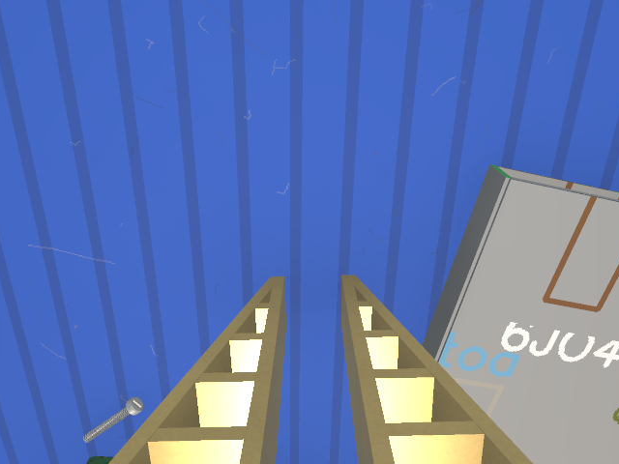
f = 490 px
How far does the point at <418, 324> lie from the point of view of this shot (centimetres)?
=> 16 centimetres
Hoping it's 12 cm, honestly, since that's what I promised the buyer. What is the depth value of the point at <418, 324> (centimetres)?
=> 16 centimetres
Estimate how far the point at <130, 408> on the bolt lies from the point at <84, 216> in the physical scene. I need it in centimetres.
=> 6.9 centimetres
